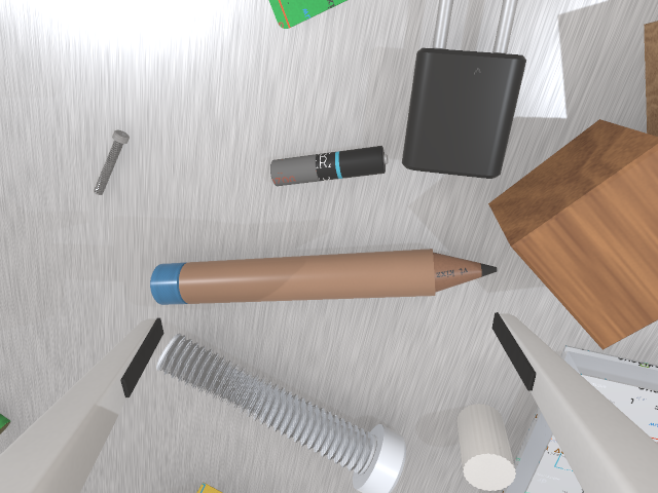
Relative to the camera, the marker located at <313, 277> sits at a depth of 17.8 cm.
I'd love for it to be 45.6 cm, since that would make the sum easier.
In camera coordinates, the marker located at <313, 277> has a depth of 17.8 cm.
